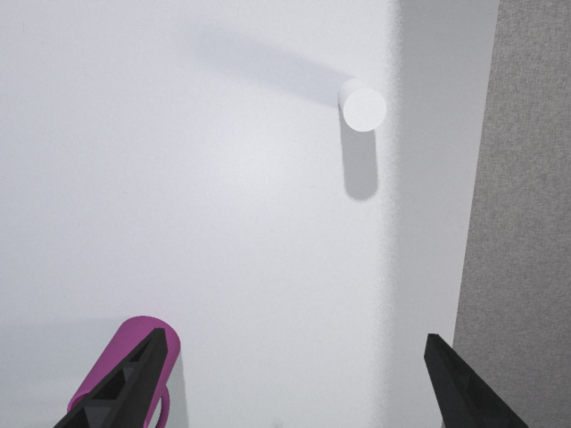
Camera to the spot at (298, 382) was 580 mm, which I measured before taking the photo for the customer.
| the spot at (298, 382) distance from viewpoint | 580 mm. |
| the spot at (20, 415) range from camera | 645 mm. |
